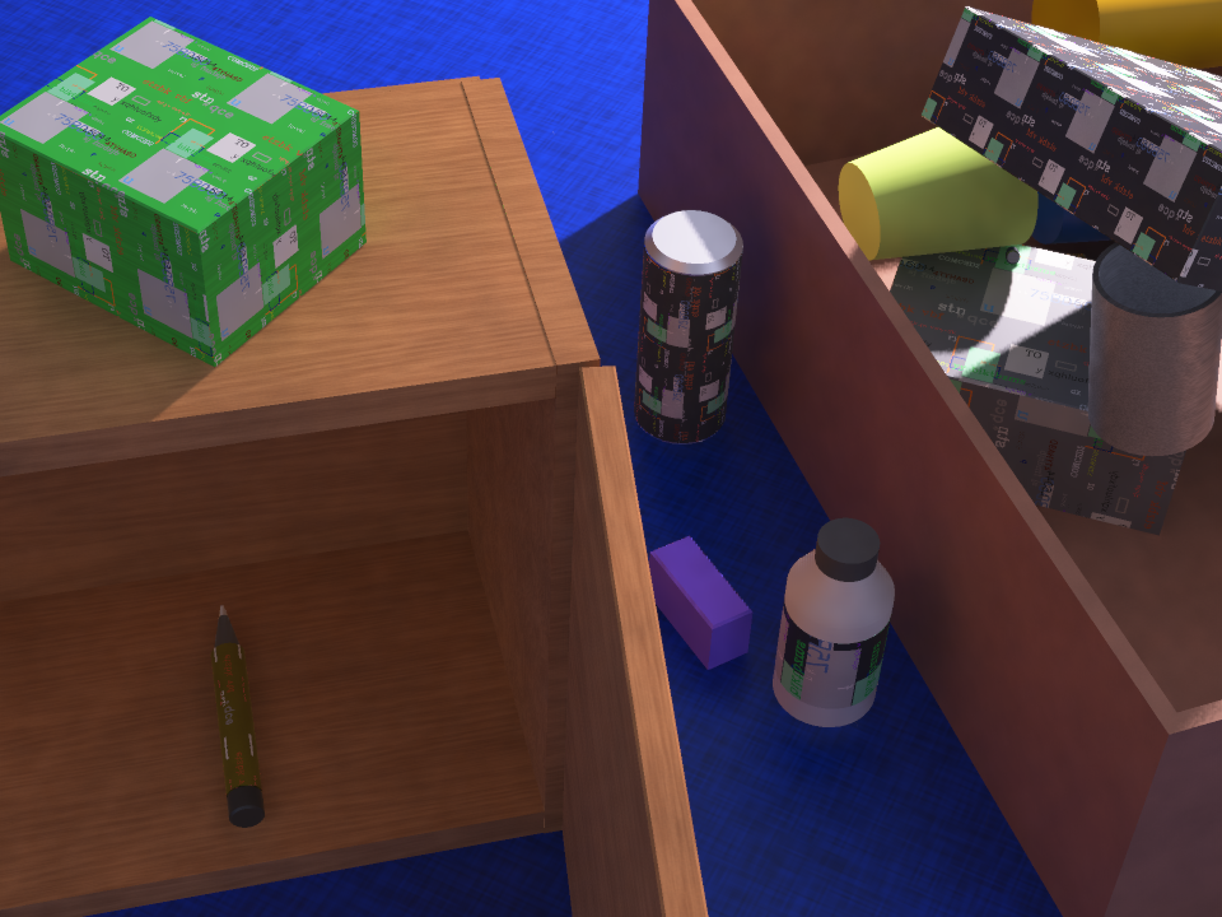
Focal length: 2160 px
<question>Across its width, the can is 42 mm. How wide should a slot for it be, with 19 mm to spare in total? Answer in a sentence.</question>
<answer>That comes to 61 mm.</answer>
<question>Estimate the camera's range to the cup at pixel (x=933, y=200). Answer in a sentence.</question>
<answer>The camera is separated from the cup at pixel (x=933, y=200) by 969 mm.</answer>
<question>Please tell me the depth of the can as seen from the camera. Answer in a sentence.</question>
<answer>Measured from the camera, the can is 952 mm away.</answer>
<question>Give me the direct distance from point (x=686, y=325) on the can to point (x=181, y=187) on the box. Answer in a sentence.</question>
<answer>Measured point to point, point (x=686, y=325) on the can and point (x=181, y=187) on the box are 348 mm apart.</answer>
